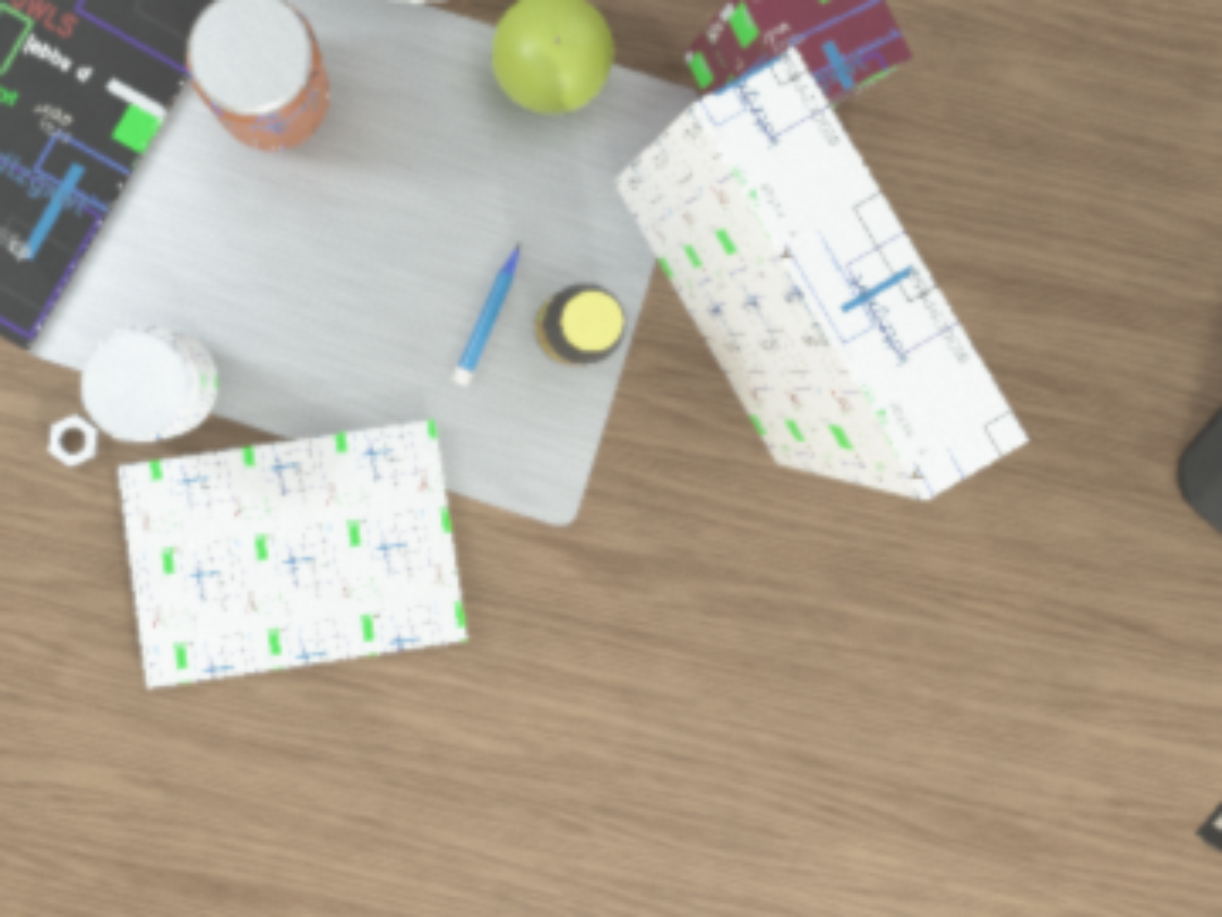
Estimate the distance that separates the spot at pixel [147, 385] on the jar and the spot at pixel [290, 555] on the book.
About 161 millimetres.
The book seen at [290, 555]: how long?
It's 184 millimetres long.
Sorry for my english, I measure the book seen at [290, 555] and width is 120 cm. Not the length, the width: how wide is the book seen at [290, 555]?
Roughly 124 millimetres. The 120 cm figure must have the wrong number or unit.
